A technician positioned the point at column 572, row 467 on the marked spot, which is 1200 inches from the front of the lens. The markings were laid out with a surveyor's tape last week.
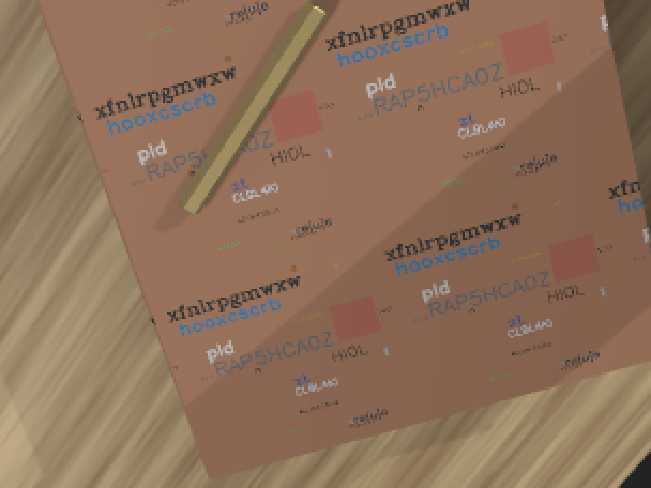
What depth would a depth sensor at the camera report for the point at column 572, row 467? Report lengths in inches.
Roughly 17.1 inches. The 1200 inches figure must have the wrong number or unit.

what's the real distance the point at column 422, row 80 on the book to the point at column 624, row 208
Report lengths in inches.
2.9 inches

